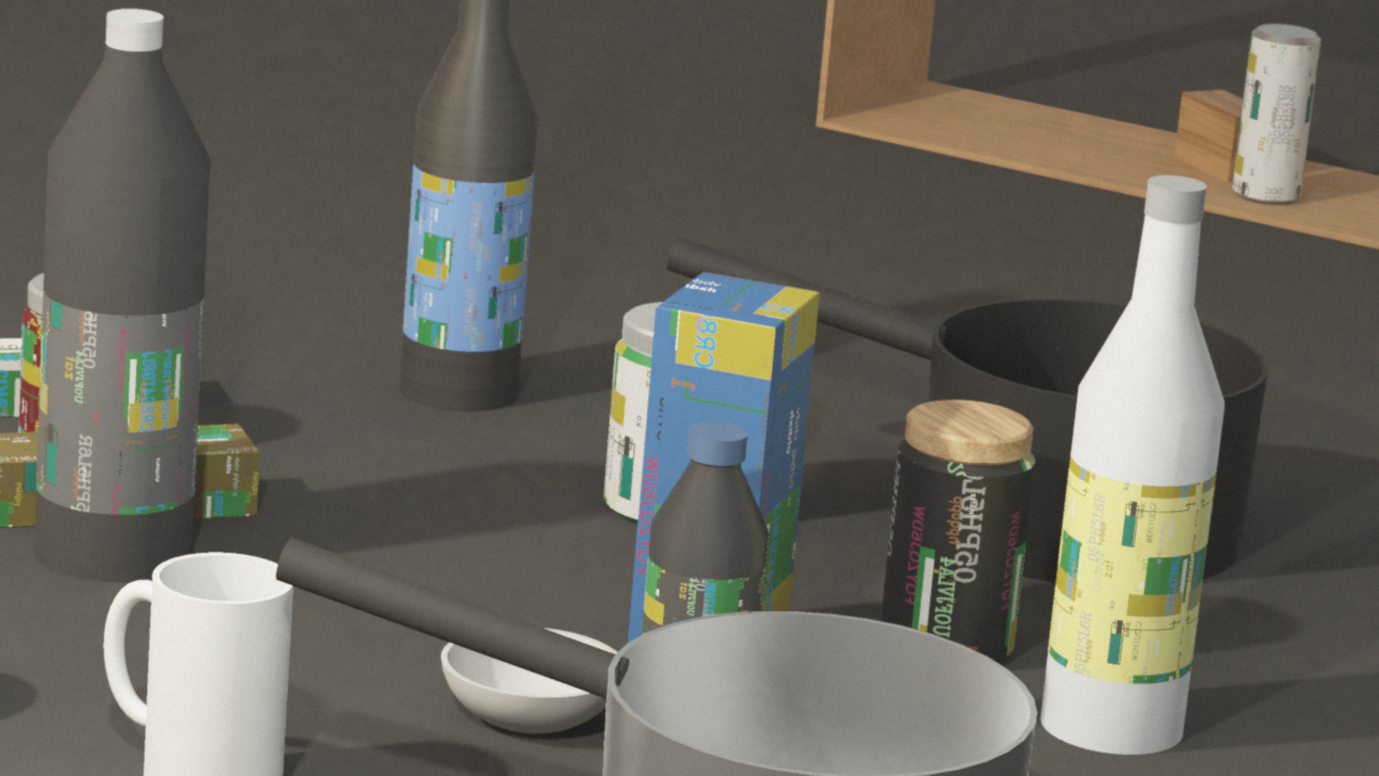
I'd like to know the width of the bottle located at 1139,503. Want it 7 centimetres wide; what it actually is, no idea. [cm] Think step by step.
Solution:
Depth ~ 217.1 cm
Opposite edges: (1070, 455), (1215, 473)
Size in the image = sqrt((1215 - 1070)**2 + (473 - 455)**2) = 146 px
Focal length ~ 4190 px
Actual size = depth * size in the image / focal length = 217.1 * 146 / 4190 = 7.6 cm
